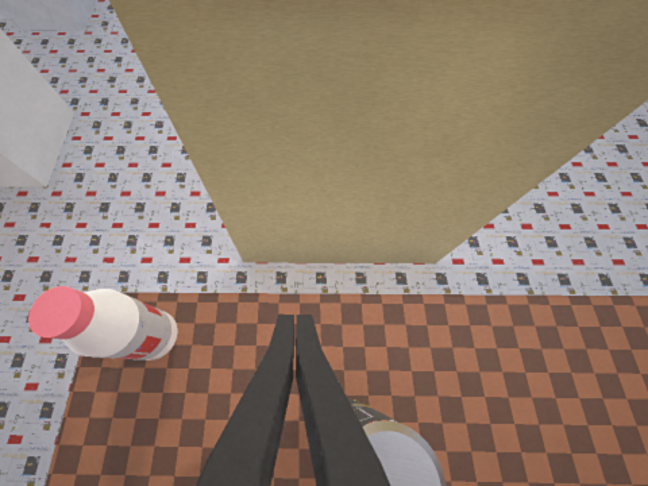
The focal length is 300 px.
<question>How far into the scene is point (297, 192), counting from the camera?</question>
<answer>73.7 cm</answer>
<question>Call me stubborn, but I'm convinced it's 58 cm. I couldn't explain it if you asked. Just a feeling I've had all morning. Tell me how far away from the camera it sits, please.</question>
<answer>73.7 cm</answer>
